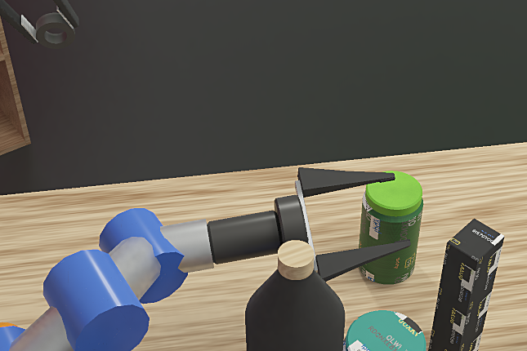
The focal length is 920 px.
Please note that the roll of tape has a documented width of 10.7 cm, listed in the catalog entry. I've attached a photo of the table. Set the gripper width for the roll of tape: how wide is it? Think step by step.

True span = 10.7 cm (given)
There's nothing to calculate: the width is 10.7 cm.
